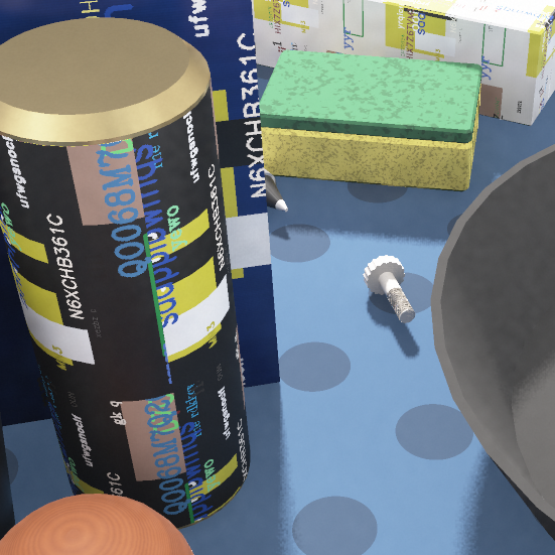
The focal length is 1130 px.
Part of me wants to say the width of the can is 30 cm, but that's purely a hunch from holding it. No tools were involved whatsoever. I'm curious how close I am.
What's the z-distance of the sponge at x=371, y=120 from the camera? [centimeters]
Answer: 43.7 cm.
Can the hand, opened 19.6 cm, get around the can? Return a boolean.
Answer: True
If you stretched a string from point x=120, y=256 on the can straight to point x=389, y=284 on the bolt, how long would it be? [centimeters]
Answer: 15.2 cm.
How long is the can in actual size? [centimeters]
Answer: 13.7 cm.
